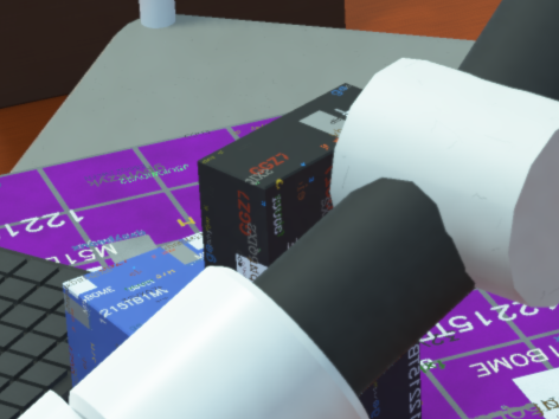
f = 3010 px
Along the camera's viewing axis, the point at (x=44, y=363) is 1.4 m out.
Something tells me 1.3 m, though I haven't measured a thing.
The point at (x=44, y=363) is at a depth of 1.4 m.
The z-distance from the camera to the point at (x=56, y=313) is 1.4 m.
